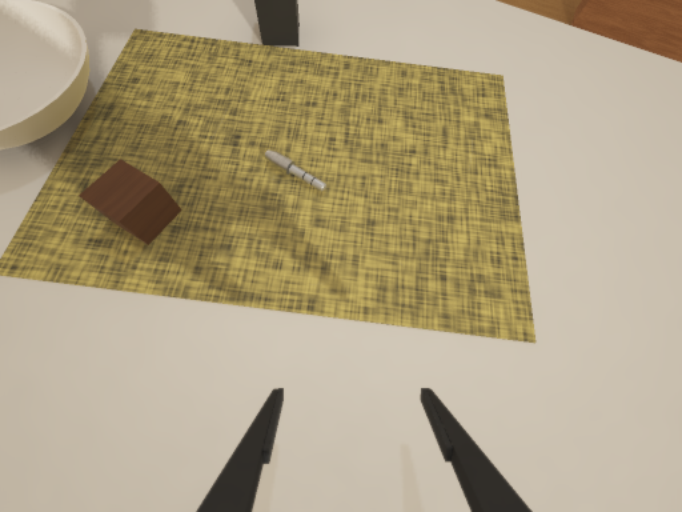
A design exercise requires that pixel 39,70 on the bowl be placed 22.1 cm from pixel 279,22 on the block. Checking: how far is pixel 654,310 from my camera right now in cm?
20.6 cm
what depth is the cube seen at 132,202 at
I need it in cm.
18 cm
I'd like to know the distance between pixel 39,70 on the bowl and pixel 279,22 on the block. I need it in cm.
19.9 cm
